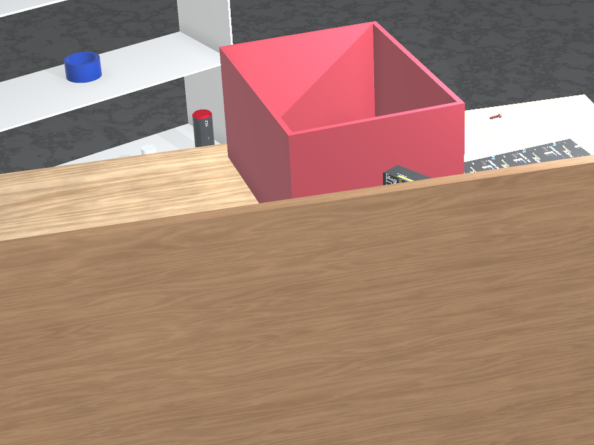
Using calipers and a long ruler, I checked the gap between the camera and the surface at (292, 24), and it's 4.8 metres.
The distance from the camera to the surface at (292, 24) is 4.8 metres.
